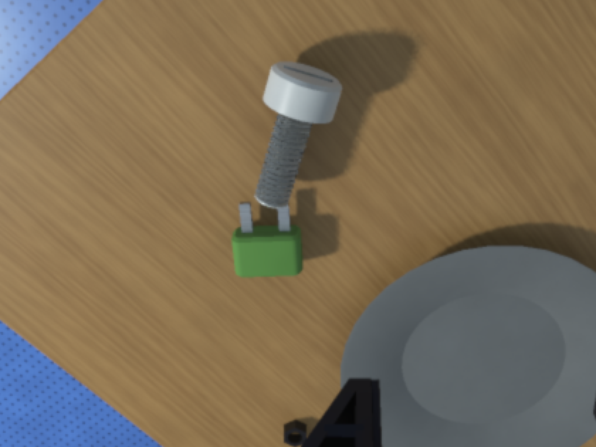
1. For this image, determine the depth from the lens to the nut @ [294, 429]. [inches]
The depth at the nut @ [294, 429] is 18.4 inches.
18.4 inches
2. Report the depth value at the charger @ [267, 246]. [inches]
15.4 inches
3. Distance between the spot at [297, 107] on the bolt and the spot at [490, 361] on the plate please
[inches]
8.9 inches
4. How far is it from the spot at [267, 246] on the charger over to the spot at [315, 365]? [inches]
4.2 inches
